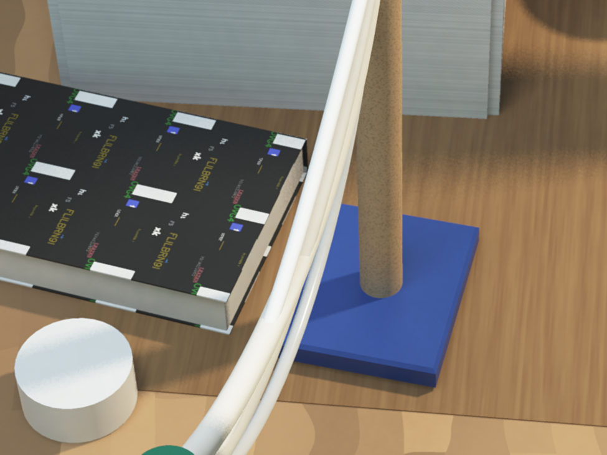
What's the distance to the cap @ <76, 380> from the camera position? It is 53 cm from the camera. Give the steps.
Distance = 53.0 cm (from the question)
No estimate is needed, so the answer is 53.0 cm.
